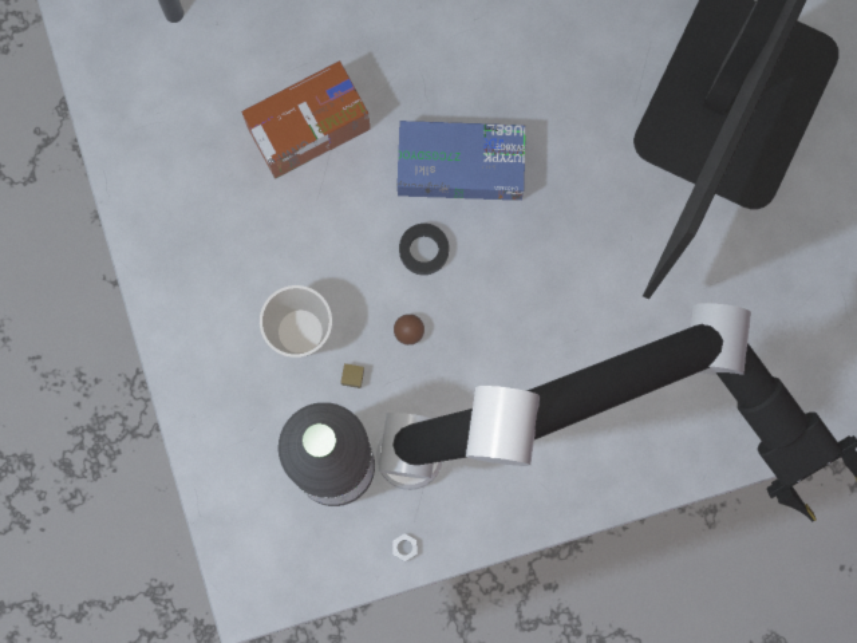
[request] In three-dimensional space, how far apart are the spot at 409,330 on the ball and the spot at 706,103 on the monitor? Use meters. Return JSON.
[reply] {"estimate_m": 0.42}
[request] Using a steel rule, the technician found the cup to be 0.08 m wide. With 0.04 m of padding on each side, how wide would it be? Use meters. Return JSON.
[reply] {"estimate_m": 0.16}
